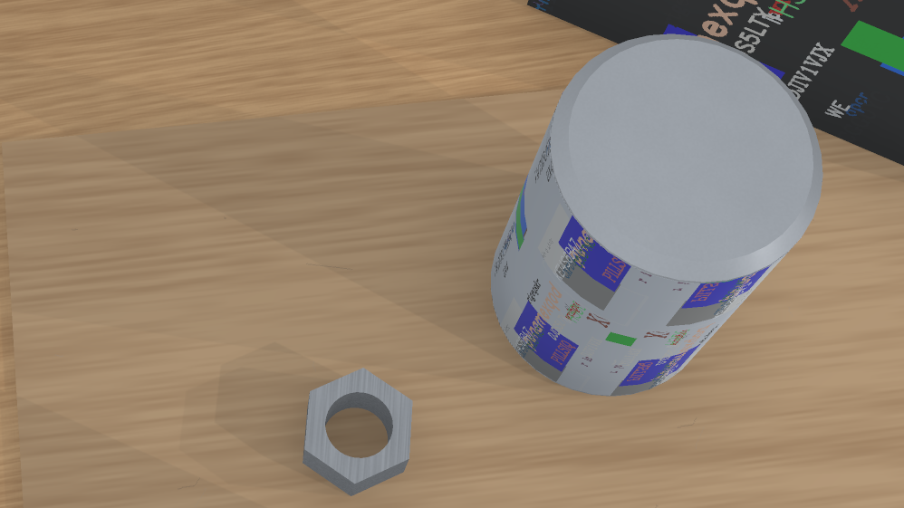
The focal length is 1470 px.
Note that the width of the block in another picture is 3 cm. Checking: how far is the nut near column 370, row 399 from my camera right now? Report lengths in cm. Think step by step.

Physical size ≈ 3.2 cm
Opposite edges: (305, 427), (409, 436)
Apparent size = √((409 − 305)² + (436 − 427)²) = 104 px
Depth = focal length × physical size ÷ apparent size = 1470 × 3.2 ÷ 104 = 45.2 cm
